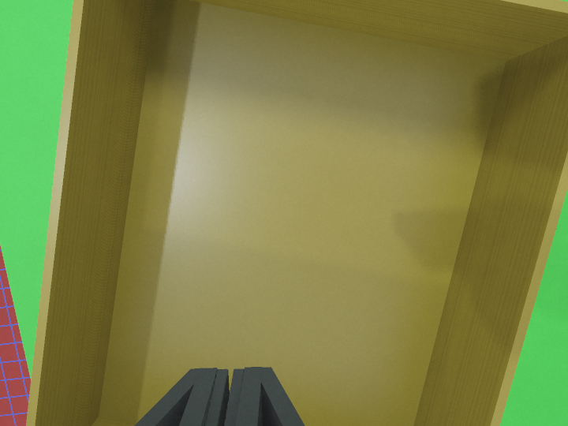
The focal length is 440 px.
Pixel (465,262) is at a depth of 25 centimeters.
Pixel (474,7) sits 18 centimeters from the camera.
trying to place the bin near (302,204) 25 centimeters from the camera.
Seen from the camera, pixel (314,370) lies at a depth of 27 centimeters.
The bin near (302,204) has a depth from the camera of 26 centimeters.
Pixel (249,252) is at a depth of 26 centimeters.
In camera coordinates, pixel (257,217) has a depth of 26 centimeters.
